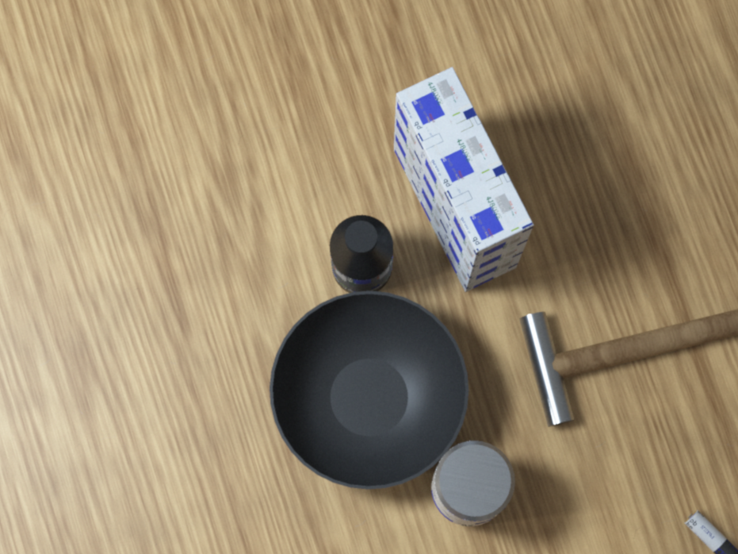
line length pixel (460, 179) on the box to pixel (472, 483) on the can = 0.28m
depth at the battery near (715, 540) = 1.8m
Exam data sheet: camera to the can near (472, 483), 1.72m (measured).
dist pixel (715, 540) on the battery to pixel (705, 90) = 0.45m
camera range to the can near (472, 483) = 1.72m
